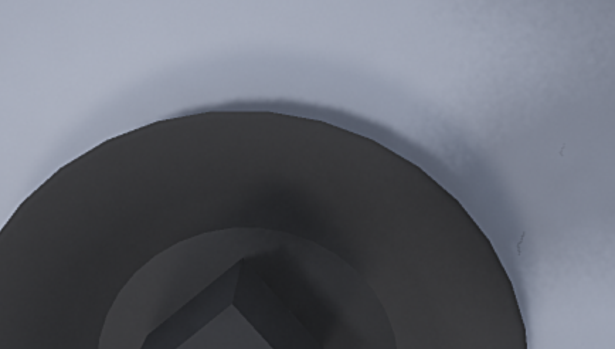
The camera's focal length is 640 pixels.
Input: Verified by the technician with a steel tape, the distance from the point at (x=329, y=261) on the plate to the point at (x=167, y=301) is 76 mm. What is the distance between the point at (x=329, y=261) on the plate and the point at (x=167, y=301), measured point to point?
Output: 76 mm.
